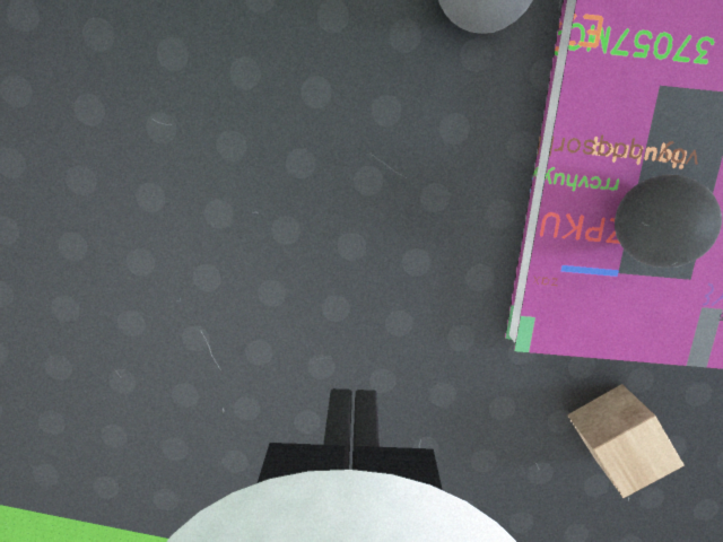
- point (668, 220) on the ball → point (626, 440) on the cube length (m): 0.108
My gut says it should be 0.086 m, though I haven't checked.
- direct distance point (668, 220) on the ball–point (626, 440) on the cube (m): 0.108
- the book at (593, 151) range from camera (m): 0.228
